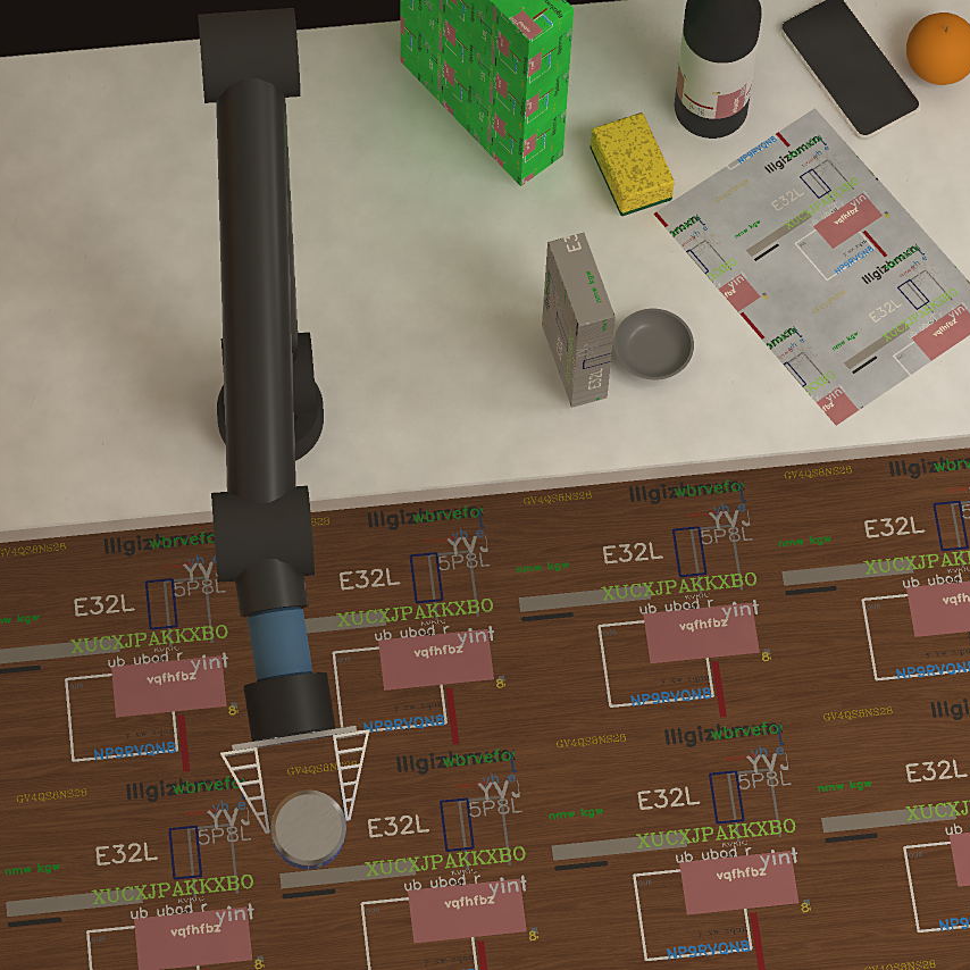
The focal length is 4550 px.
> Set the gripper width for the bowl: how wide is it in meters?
0.08 meters
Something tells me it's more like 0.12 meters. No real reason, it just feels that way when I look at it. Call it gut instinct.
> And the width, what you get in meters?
0.08 meters
